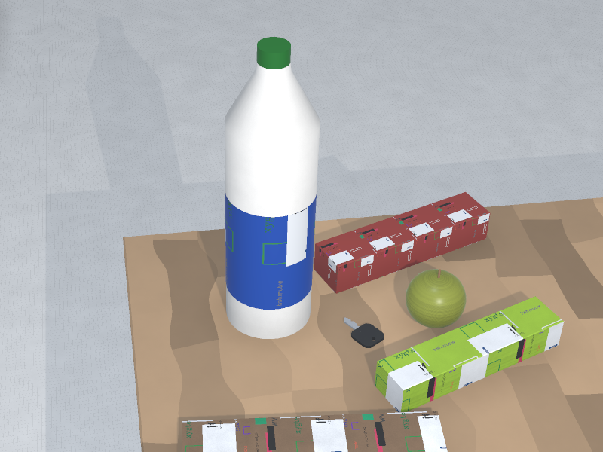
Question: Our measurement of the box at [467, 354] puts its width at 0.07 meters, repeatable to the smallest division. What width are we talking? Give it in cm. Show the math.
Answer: Physical size: about 7.0 cm (as stated)
There's nothing to calculate: the width is 7.0 cm.
